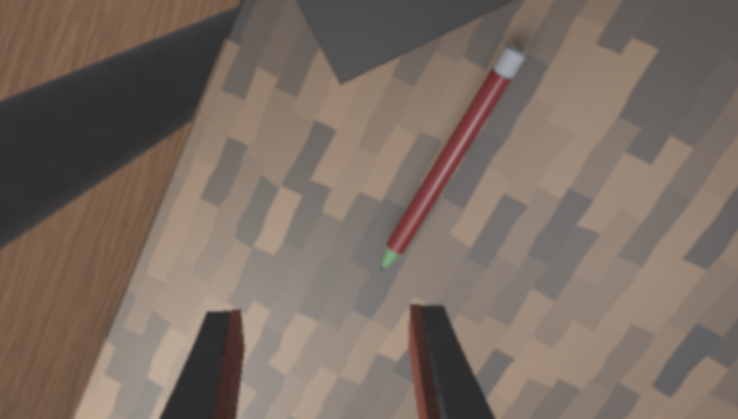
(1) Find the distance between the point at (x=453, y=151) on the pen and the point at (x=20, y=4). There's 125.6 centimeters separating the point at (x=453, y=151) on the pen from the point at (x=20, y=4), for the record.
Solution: 125.6 centimeters
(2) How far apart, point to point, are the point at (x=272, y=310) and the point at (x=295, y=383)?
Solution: I get 3.7 centimeters.
